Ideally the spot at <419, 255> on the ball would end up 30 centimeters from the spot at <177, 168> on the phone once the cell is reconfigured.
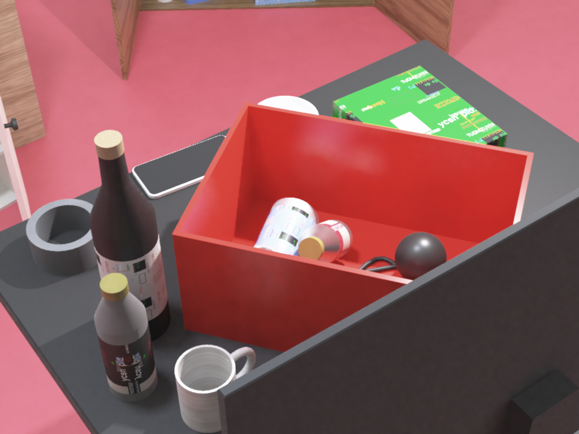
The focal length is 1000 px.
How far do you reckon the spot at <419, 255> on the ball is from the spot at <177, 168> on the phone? ~41.2 centimeters
